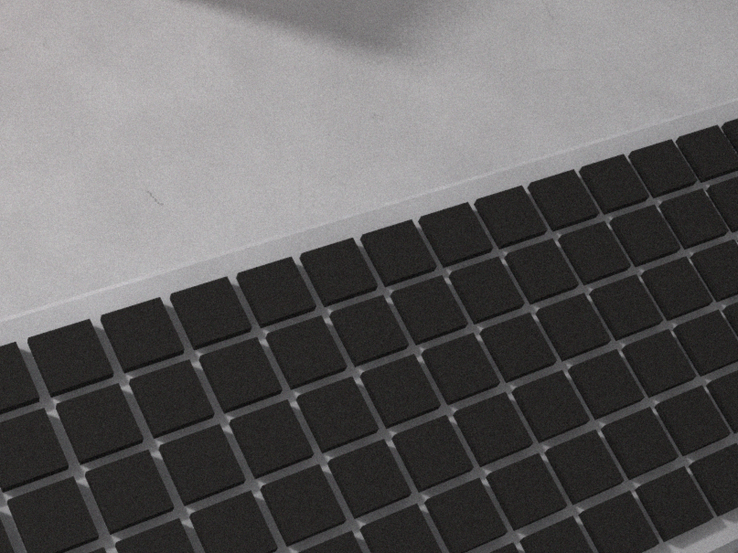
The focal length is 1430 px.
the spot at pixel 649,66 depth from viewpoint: 0.48 metres
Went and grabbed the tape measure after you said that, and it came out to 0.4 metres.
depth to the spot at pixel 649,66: 0.4 metres
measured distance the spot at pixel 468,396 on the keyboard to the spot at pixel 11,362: 0.098 metres
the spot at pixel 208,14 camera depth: 0.37 metres
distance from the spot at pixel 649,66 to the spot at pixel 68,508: 0.208 metres
